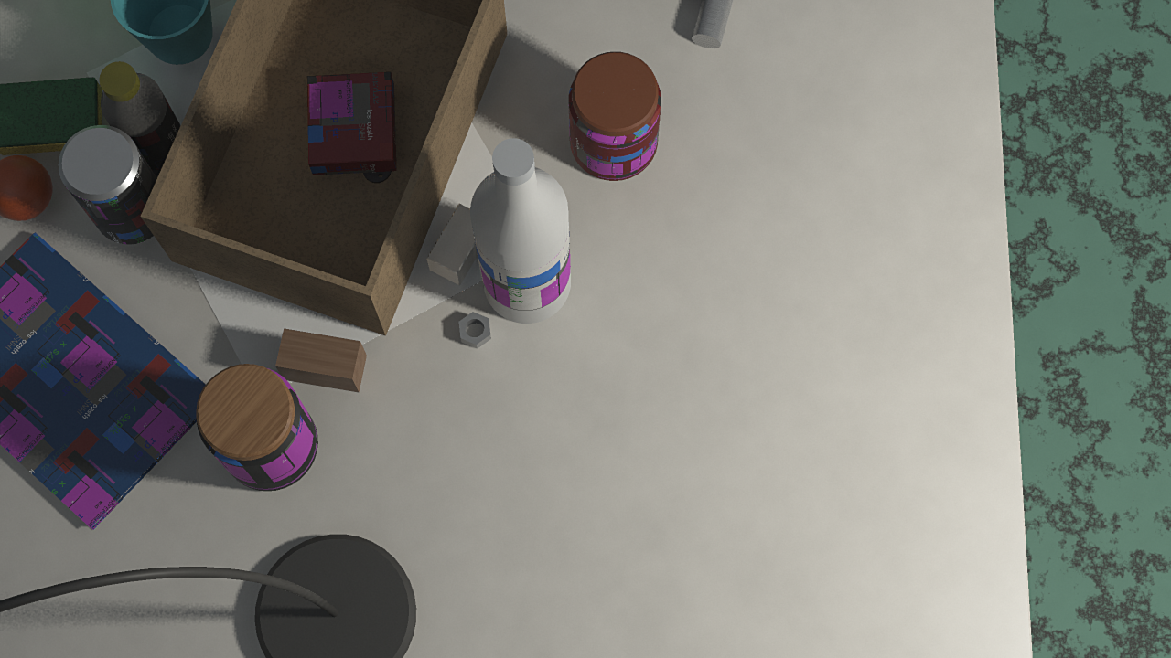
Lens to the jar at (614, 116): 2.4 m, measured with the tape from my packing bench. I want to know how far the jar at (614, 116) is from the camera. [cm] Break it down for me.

Depth = 240.0 cm (as stated)
Answer: 240.0 cm
